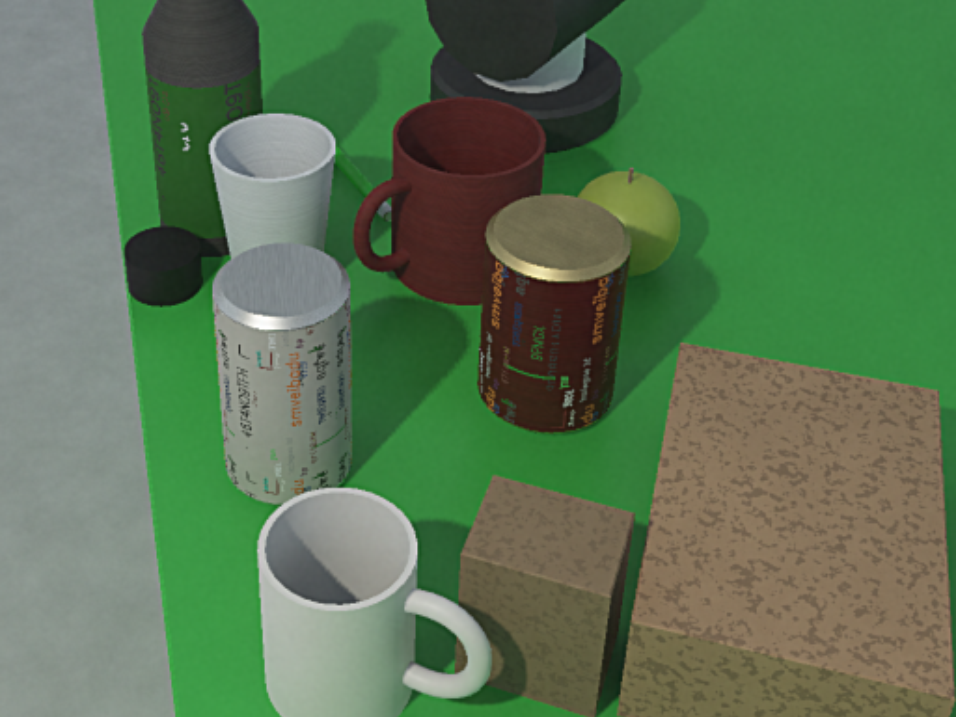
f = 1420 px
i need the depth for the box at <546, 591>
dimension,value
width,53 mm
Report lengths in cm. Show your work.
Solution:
Real span ≈ 5.3 cm (from the question)
Edges: (461, 574), (619, 617)
Span in the image = sqrt((619 - 461)^2 + (617 - 574)^2) = 164 px
Distance = focal length * real span / span in the image = 1420 * 5.3 / 164 = 45.9 cm
